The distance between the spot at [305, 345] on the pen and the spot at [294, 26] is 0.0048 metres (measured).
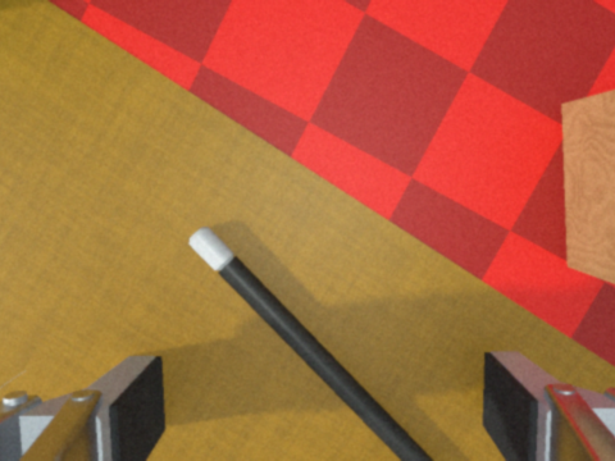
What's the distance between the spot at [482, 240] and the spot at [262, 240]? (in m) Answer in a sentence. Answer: I get 0.064 metres.
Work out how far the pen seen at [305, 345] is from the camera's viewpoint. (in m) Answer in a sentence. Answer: Its depth is about 0.132 metres.
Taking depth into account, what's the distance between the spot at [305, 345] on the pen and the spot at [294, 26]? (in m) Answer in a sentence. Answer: 0.0048 metres can't be right. It looks like about 0.088 metres.
